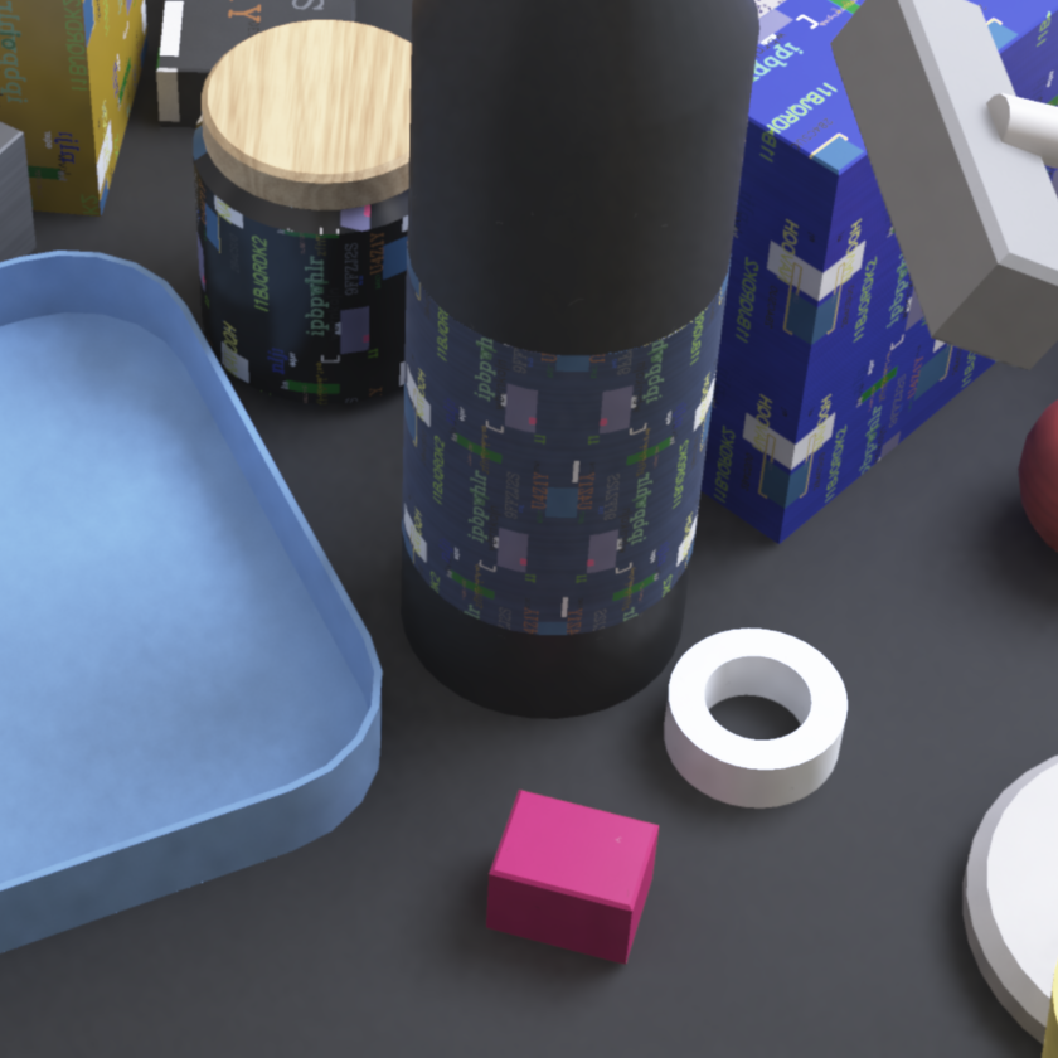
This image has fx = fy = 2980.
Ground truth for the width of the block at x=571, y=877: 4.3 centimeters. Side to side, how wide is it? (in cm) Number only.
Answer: 4.3
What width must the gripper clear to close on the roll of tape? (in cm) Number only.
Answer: 5.1
